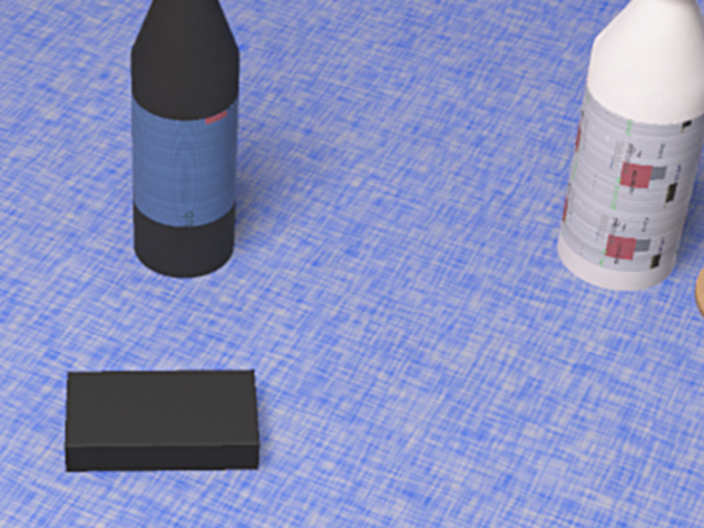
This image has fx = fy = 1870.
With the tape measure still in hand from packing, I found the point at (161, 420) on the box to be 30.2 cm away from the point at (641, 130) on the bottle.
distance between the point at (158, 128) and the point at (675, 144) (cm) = 28
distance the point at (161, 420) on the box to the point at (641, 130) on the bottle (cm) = 30.2
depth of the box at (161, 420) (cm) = 97
